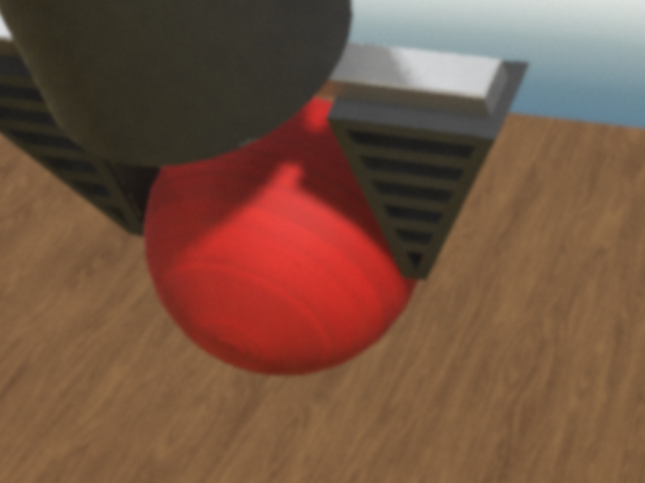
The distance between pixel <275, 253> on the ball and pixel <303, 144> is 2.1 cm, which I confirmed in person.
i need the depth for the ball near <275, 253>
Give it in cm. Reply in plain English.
The depth is 51.6 cm.
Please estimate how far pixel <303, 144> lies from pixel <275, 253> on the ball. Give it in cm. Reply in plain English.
2.1 cm
